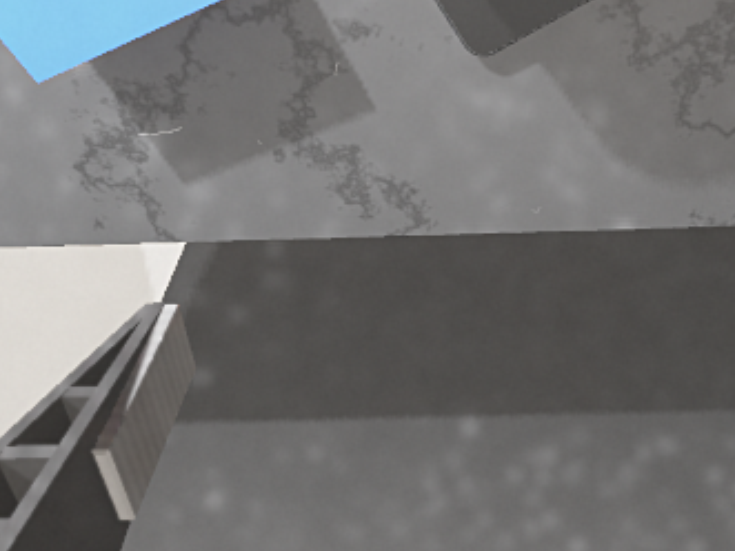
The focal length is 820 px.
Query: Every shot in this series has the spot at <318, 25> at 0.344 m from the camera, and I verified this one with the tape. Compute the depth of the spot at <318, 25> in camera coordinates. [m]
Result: 0.344
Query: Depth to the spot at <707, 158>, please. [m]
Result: 0.364
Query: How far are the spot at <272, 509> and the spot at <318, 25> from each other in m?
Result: 0.469
